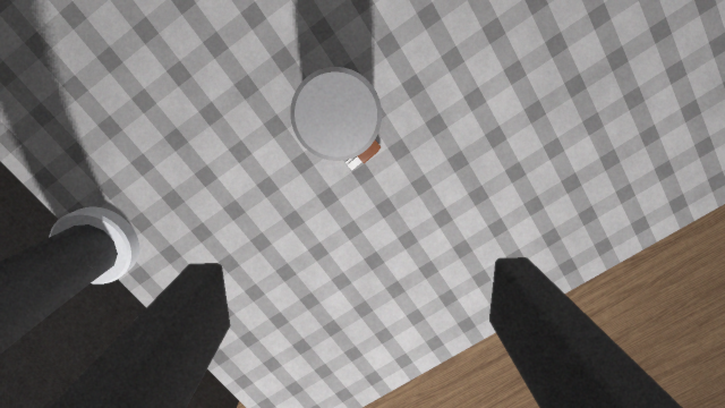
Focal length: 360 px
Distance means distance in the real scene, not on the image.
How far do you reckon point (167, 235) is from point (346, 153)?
Roughly 26.7 cm.
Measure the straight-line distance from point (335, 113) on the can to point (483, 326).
Roughly 35.4 cm.
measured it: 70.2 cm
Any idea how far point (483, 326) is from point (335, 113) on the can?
70.2 cm.
